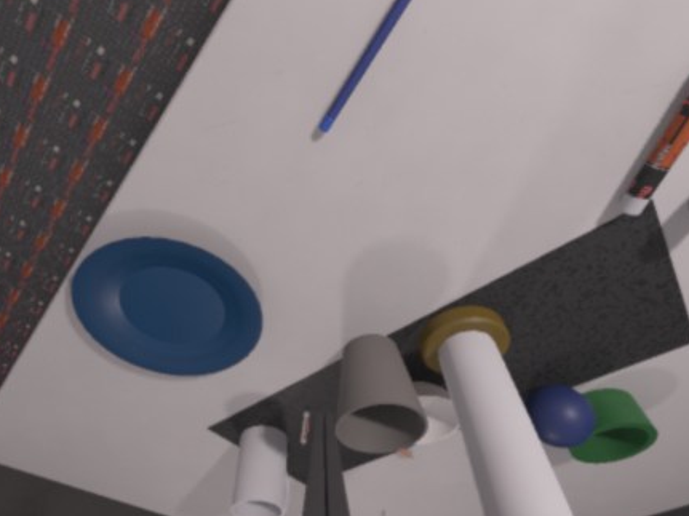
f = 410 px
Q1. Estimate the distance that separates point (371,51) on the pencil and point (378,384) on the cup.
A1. 26.9 cm

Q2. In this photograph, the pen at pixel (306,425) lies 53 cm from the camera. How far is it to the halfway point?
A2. 26.5 cm

